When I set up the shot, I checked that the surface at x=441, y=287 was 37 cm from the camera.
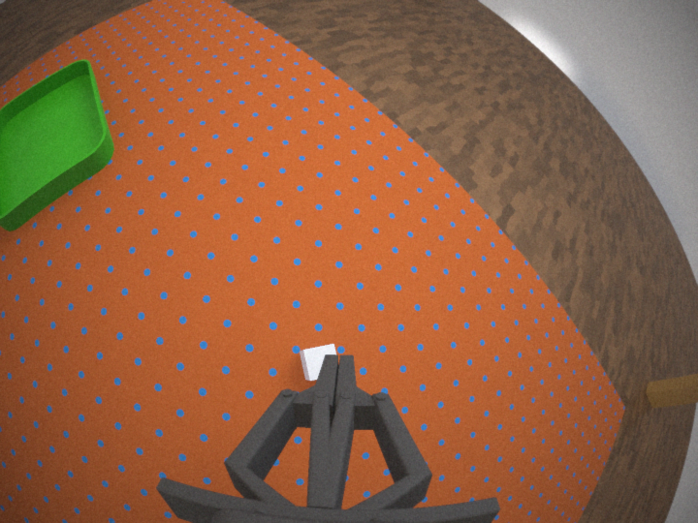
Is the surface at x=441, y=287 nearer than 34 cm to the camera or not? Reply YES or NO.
NO
